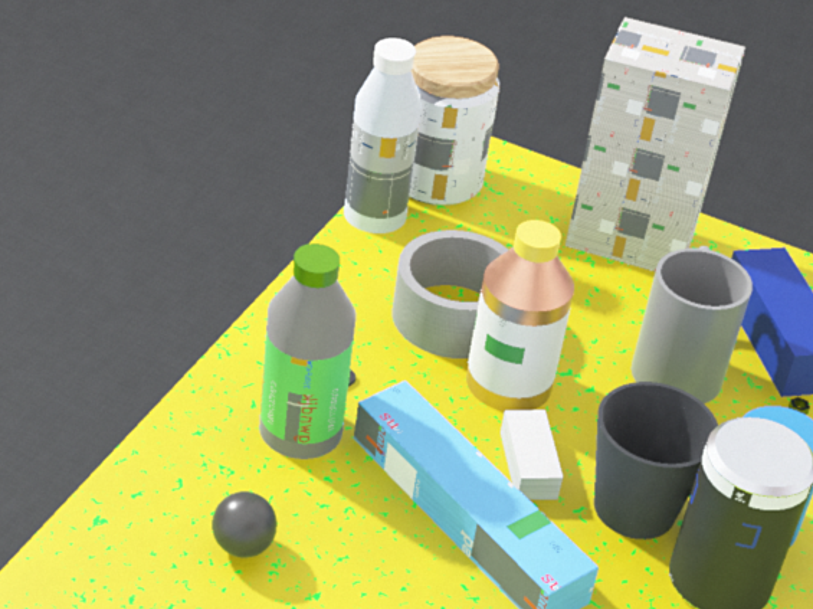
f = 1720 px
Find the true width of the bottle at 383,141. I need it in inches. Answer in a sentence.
The width across the bottle at 383,141 works out to 2 inches.

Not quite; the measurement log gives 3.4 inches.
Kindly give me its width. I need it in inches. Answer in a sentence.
The width across the bottle at 383,141 works out to 3.4 inches.

